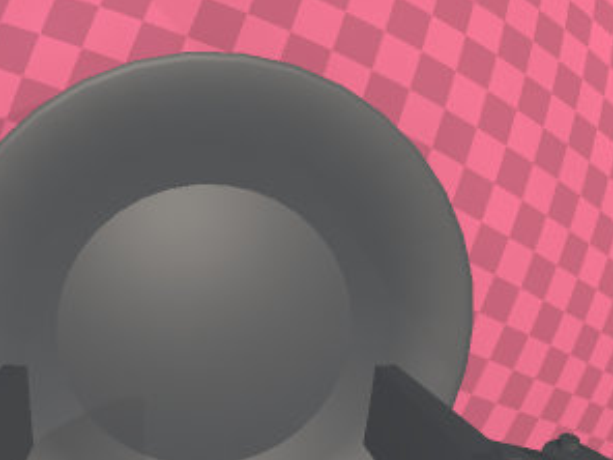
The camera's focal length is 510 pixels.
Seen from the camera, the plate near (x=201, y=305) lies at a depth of 17cm.
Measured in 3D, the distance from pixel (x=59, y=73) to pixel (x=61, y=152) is 3cm.
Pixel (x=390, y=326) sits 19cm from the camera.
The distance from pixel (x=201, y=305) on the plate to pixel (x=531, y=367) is 16cm.
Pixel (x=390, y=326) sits 19cm from the camera.
